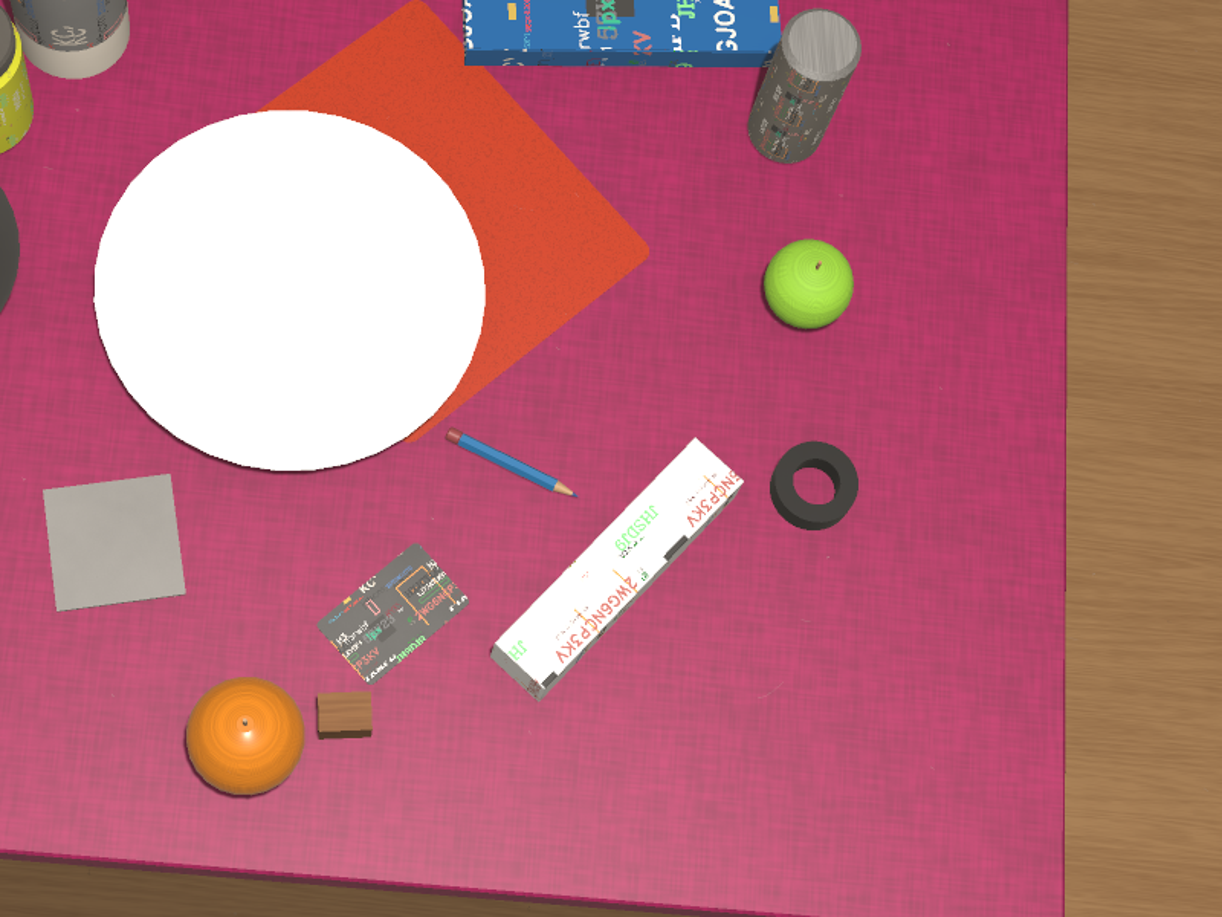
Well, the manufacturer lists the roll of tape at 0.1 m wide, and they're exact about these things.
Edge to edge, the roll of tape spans 0.1 m.
